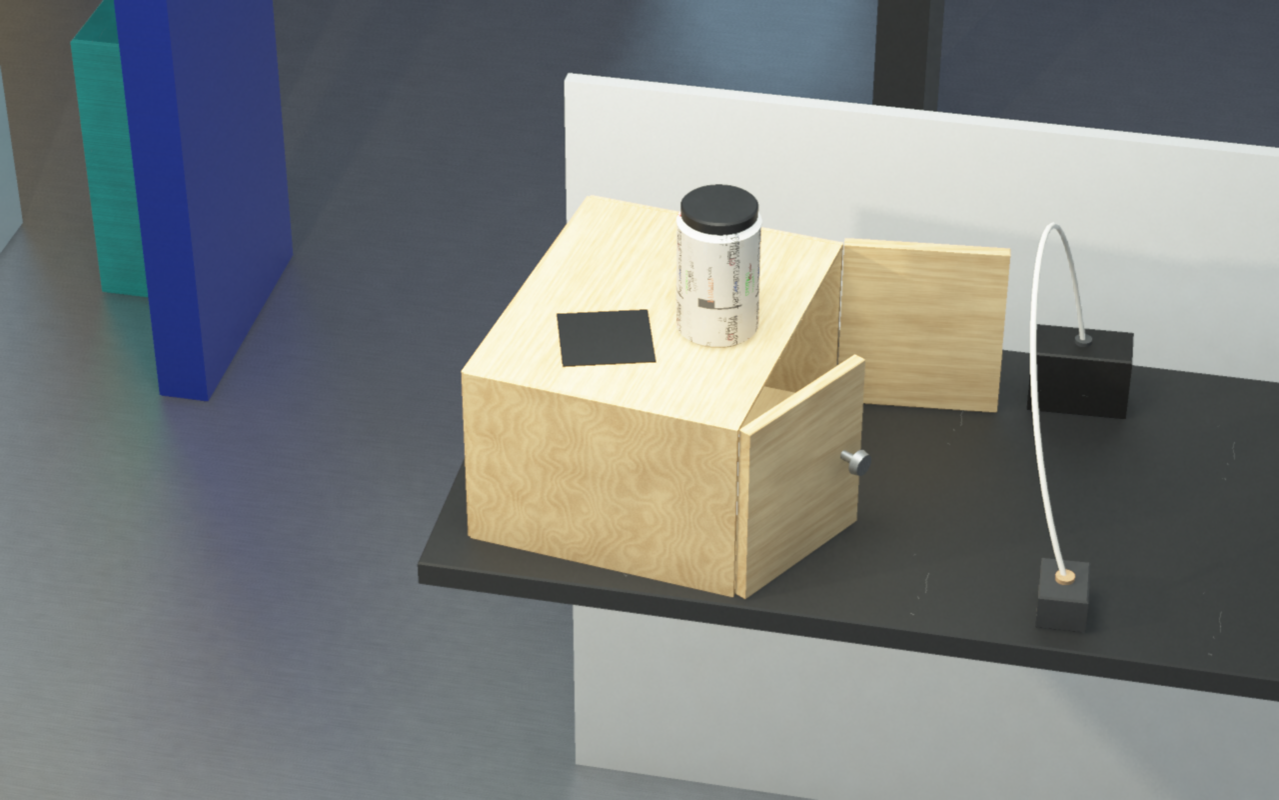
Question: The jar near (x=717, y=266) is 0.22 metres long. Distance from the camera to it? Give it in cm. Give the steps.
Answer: Real span = 22.0 cm, as given
Edges: (717, 347), (719, 184)
Span in pixels = sqrt((719 - 717)^2 + (347 - 184)^2) = 163 px
Focal length ≈ 2900 px
Distance from the camera = focal length * real span / span in pixels = 2900 * 22.0 / 163 = 391.4 cm
